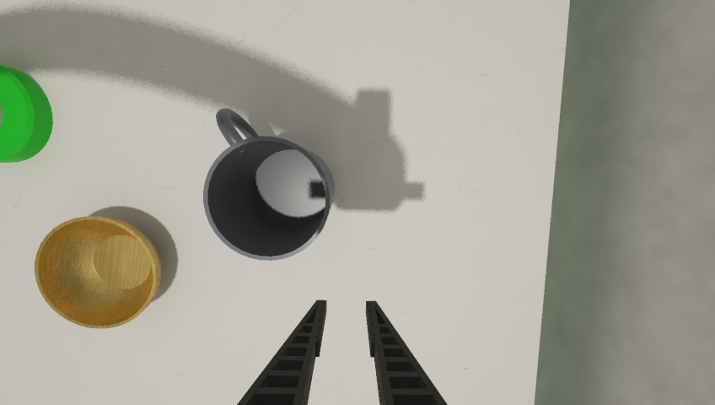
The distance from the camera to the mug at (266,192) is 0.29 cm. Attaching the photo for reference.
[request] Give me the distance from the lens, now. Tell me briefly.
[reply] That 0.29 cm doesn't fit this picture. I'd estimate 0.295 metres.
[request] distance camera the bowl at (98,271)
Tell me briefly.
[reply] It's about 0.297 metres away.
